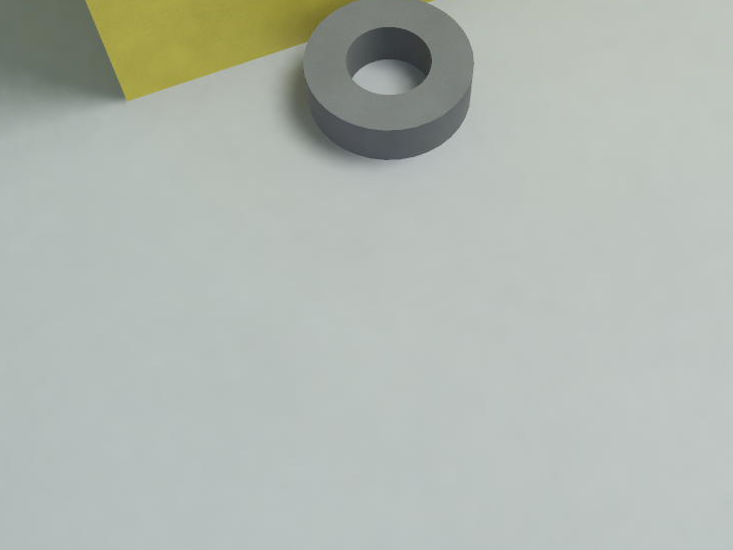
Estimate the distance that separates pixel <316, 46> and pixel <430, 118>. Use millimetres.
53 mm
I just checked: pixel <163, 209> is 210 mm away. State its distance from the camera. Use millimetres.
210 mm
